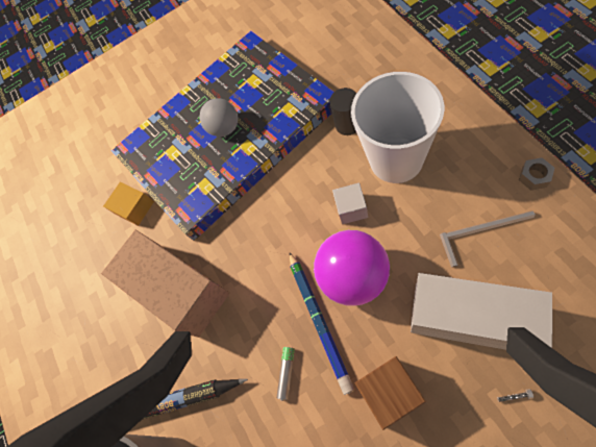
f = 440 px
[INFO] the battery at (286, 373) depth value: 38.8 centimeters.
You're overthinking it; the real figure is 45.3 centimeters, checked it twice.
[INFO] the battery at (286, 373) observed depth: 45.3 centimeters.
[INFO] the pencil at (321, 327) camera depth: 46.2 centimeters.
